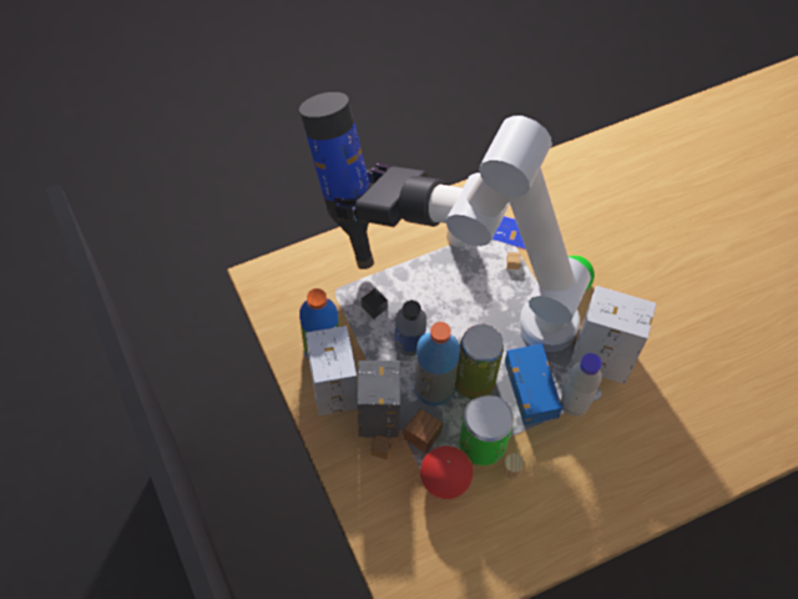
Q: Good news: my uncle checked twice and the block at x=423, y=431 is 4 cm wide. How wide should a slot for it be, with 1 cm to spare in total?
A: 5 cm.
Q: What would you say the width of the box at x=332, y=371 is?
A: About 5 cm.
